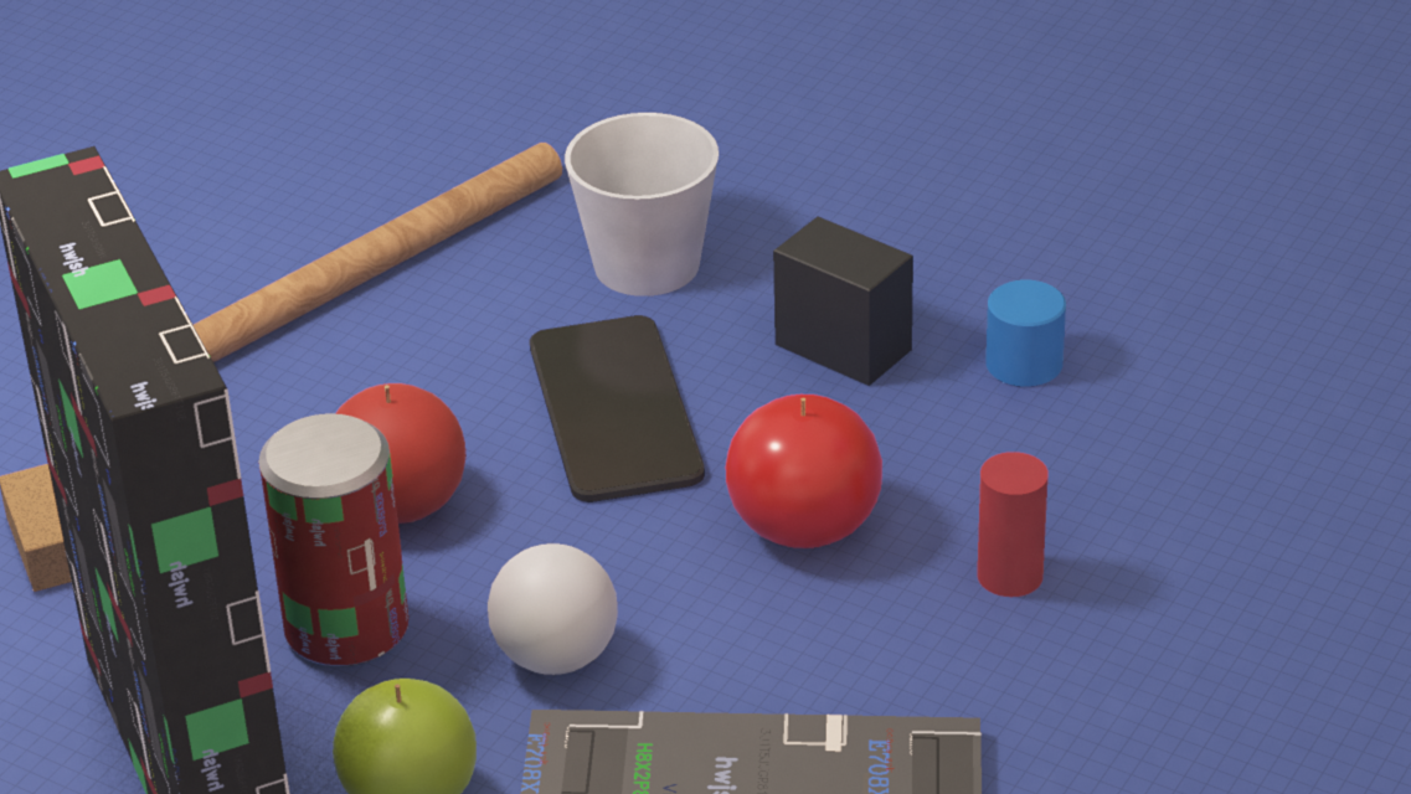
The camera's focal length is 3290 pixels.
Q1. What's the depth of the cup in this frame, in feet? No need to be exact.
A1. 6ft

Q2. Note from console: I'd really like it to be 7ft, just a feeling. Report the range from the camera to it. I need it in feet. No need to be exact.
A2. 6ft

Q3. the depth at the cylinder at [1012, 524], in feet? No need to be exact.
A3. 6ft

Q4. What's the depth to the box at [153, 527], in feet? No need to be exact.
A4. 5ft

